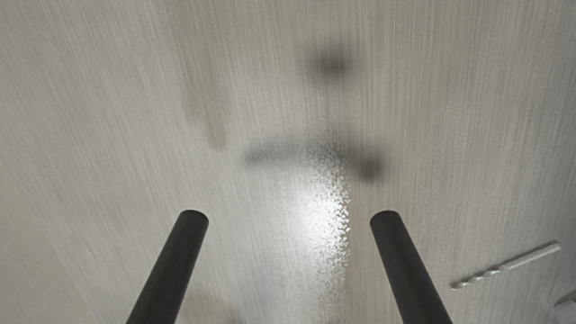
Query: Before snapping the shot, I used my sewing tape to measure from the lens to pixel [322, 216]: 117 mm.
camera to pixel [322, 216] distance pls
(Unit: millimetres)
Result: 117
